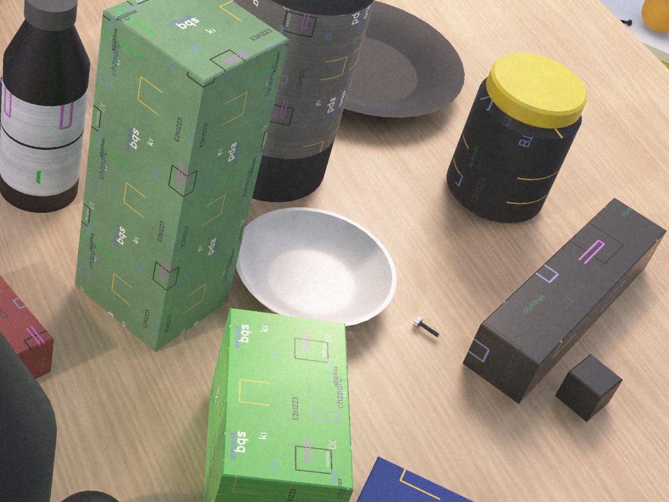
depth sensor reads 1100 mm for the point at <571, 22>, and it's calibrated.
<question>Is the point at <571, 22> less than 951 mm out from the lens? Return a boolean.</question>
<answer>false</answer>
